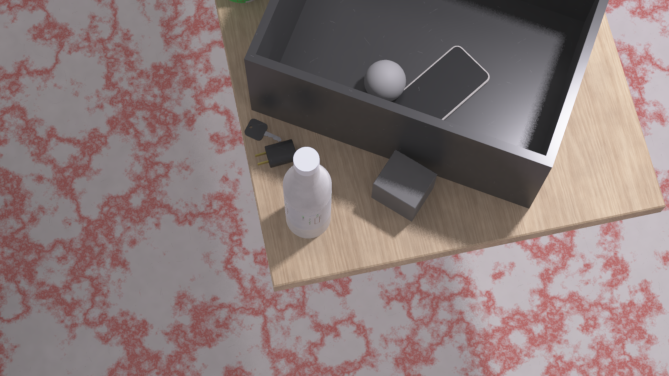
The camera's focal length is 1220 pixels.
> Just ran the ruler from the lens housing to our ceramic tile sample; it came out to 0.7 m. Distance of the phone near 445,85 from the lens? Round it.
I'd estimate 1.7 m.
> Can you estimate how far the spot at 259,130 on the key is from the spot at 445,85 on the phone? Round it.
0.3 m
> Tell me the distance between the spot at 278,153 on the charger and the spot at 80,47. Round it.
1.2 m
